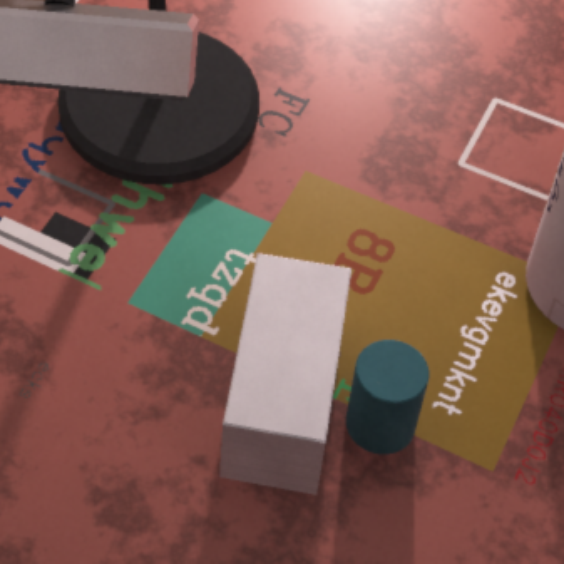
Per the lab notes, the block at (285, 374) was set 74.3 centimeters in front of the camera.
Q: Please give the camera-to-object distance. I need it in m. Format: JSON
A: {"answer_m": 0.743}
